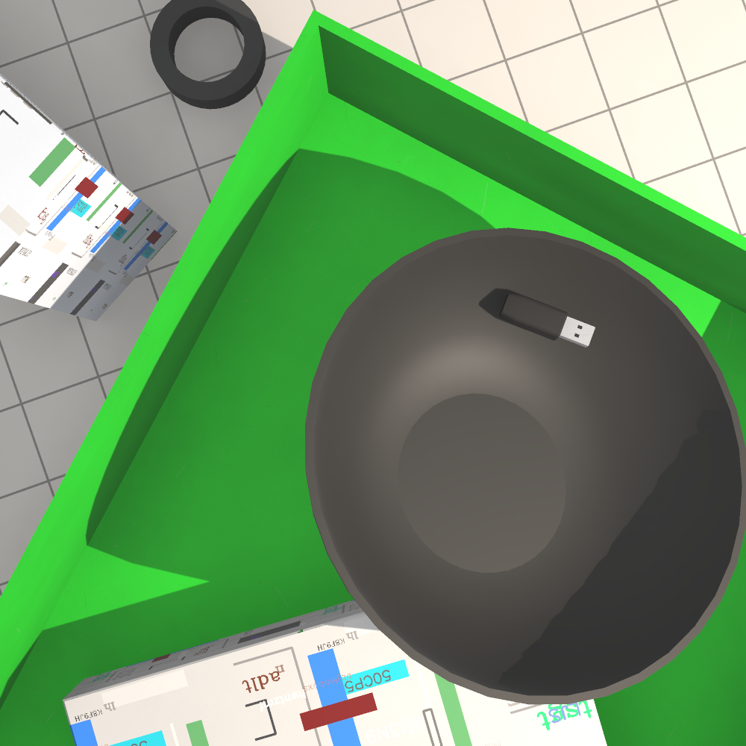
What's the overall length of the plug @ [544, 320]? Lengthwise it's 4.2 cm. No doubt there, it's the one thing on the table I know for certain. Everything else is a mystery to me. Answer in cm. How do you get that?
Real size ≈ 4.2 cm, as given
There's nothing to calculate: the length is 4.2 cm.
